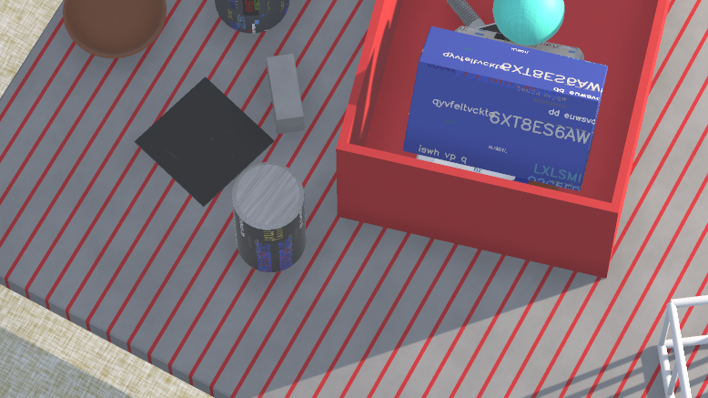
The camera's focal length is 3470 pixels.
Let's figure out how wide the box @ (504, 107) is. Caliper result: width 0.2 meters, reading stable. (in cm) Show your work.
Real size ≈ 20.0 cm, as given
So the width is 20.0 cm.
